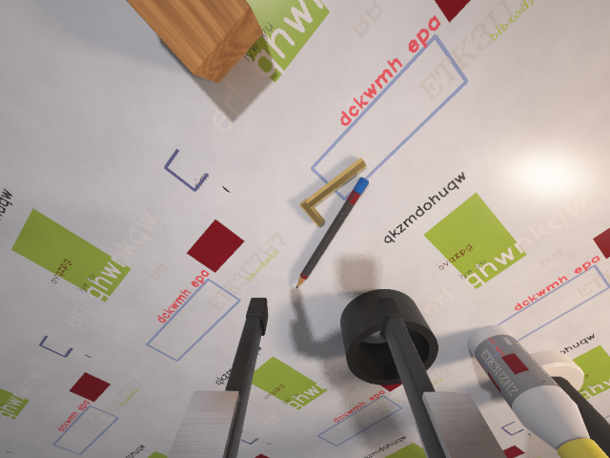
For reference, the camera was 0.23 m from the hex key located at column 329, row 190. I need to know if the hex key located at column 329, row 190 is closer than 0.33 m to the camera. Yep
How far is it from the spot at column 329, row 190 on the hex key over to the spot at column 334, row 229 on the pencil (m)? 0.039 m
